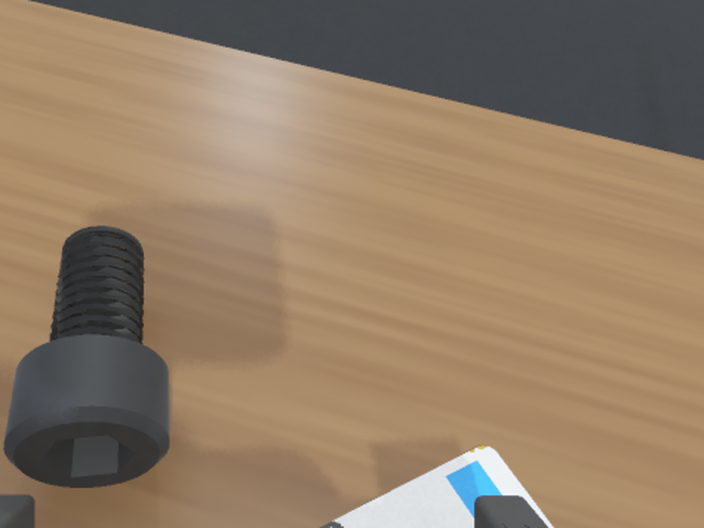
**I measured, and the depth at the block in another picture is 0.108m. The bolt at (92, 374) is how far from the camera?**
~0.123m

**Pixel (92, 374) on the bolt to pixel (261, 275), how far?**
~0.069m

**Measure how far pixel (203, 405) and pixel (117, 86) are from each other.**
~0.135m

